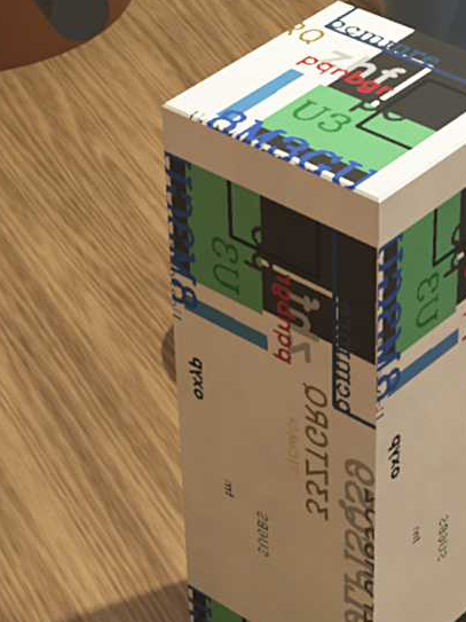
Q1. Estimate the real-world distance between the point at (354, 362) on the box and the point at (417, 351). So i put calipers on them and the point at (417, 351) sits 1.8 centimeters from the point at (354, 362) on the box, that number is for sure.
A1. 1.8 centimeters

